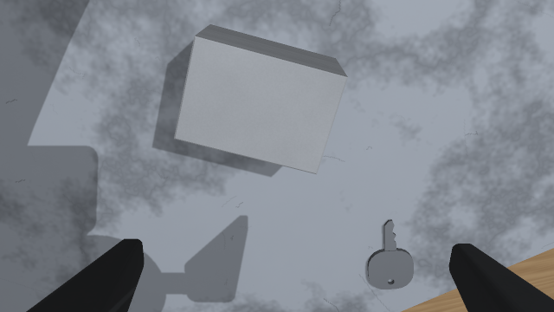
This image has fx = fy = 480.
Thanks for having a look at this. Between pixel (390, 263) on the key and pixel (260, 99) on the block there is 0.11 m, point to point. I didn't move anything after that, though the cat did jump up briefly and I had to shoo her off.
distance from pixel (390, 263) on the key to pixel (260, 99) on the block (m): 0.11
